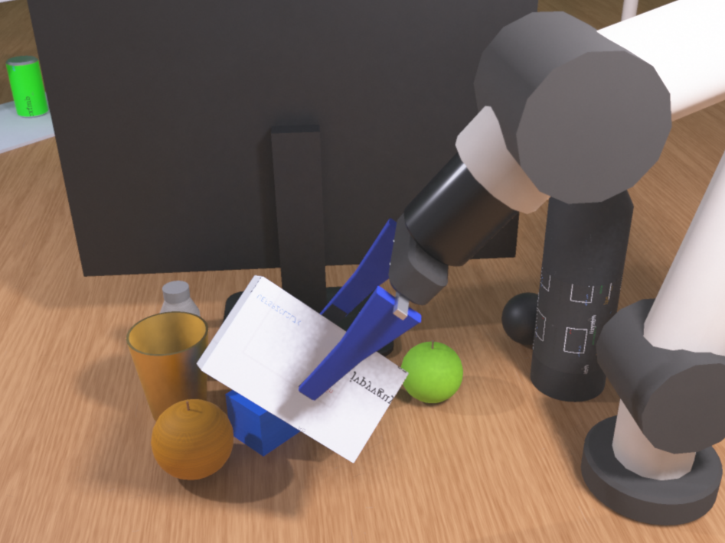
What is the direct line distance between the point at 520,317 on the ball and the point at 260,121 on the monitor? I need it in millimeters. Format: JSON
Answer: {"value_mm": 393}
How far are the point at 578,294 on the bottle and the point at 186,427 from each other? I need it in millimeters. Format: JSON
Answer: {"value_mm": 430}
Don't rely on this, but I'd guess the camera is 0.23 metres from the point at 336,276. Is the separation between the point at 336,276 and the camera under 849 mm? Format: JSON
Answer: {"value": false}
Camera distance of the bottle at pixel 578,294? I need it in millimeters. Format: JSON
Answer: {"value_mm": 888}
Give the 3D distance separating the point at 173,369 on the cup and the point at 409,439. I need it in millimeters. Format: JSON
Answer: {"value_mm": 264}
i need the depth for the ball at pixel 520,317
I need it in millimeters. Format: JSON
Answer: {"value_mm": 1022}
